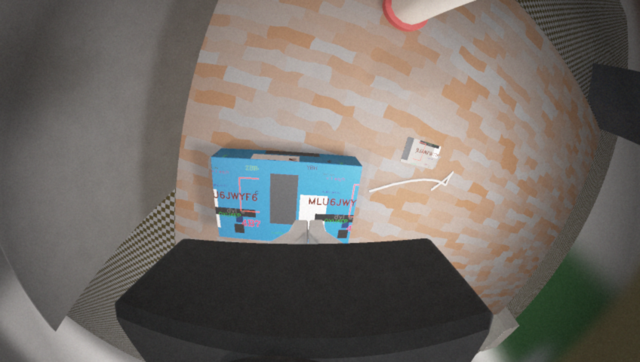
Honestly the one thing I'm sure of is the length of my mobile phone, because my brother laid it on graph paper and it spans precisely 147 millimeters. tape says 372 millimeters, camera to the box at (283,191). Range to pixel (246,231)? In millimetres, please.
397 millimeters
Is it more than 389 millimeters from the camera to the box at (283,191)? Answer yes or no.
no
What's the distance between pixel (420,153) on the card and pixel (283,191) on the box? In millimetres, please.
271 millimeters
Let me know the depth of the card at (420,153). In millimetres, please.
421 millimeters
